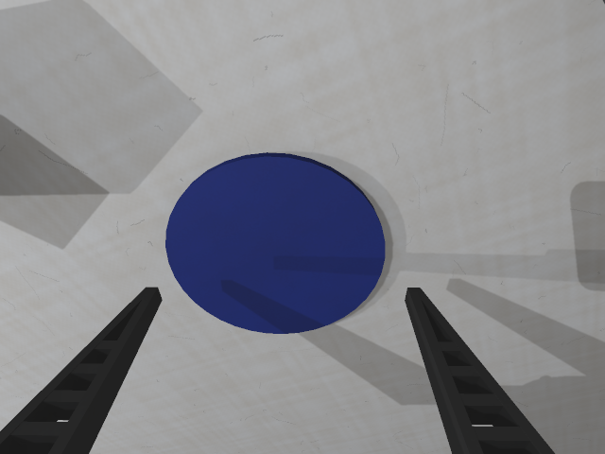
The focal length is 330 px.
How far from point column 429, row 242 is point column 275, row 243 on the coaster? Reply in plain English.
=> The direct distance between point column 275, row 243 on the coaster and point column 429, row 242 works out to 2.5 inches.
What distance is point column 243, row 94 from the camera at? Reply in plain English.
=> Along the camera's viewing axis, point column 243, row 94 is 4.2 inches out.
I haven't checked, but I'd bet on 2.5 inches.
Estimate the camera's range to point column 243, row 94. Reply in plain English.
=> The depth of point column 243, row 94 is 4.2 inches.
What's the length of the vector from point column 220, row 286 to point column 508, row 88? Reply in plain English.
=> Measured in 3D, the distance from point column 220, row 286 to point column 508, row 88 is 5.1 inches.
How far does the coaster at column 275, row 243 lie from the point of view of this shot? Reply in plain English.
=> The range from the camera to the coaster at column 275, row 243 is 5.2 inches.
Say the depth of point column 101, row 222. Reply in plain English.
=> The camera is separated from point column 101, row 222 by 5.2 inches.
